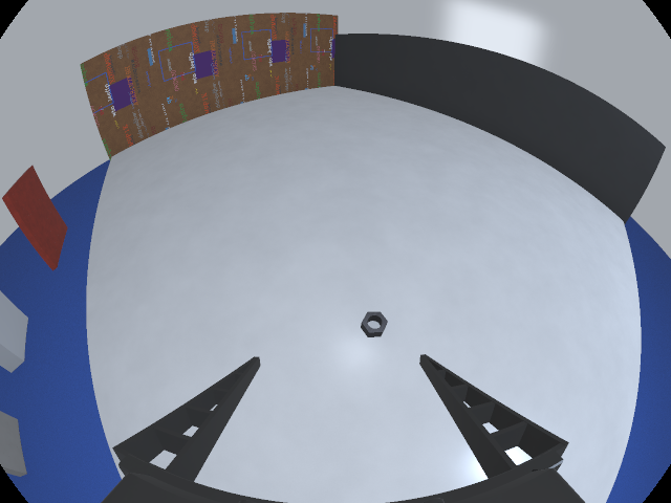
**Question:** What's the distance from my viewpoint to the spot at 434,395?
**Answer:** Close to 15.9 cm.

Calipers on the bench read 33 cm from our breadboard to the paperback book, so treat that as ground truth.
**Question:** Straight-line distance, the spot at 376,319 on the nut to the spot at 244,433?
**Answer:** The distance is about 14.3 cm.

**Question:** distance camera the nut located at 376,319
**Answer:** The nut located at 376,319 sits about 20.4 cm away.

